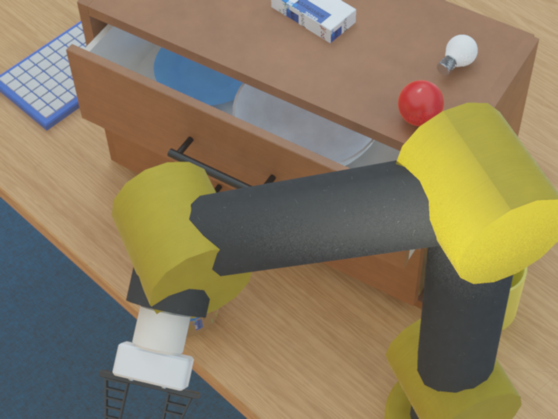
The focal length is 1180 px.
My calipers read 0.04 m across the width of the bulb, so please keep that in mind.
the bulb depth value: 1.63 m
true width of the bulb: 0.04 m
